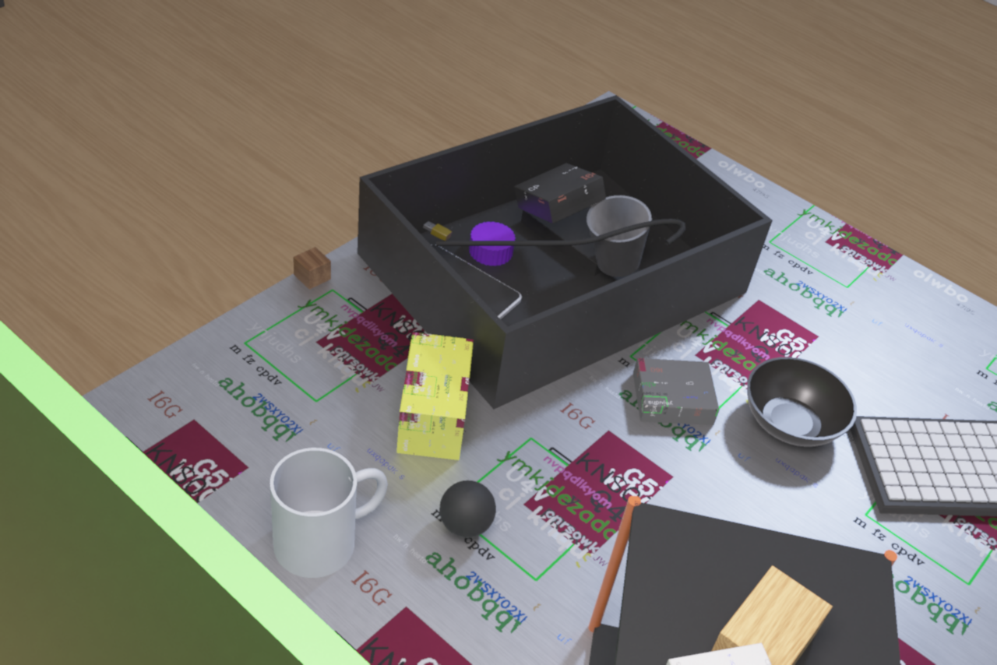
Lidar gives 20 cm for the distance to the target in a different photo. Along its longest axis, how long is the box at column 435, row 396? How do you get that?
Depth: about 120.8 cm
Edge pixels: (427, 455), (441, 335)
Span in pixels = sqrt((441 - 427)^2 + (455 - 335)^2) = 121 px
Focal length: about 1130 px
Actual span = depth * span in pixels / focal length = 120.8 * 121 / 1130 = 12.9 cm
